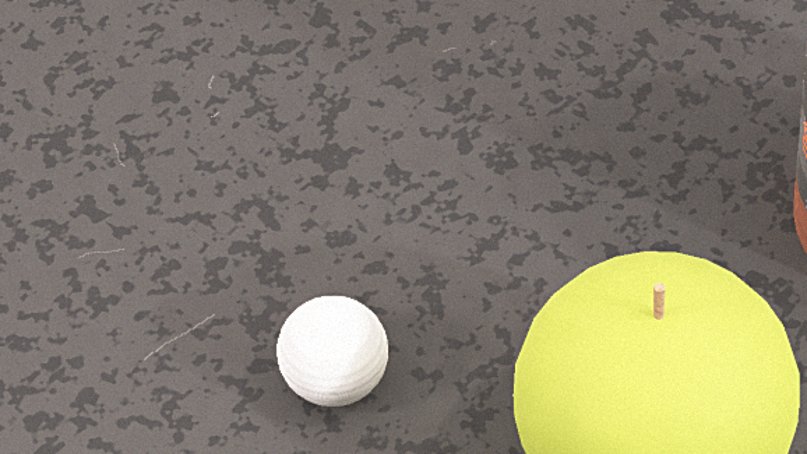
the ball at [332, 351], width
0.025 m
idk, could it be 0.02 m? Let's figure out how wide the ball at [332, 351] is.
0.025 m
